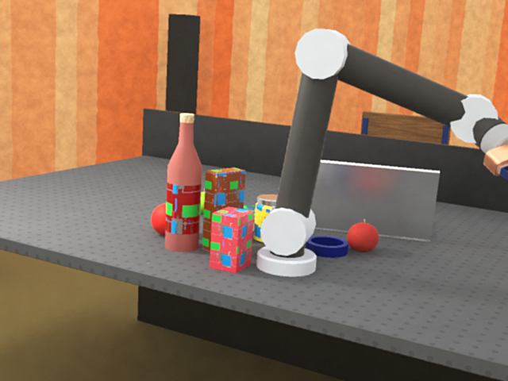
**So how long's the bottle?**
approximately 0.3 m

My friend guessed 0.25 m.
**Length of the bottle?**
approximately 0.3 m

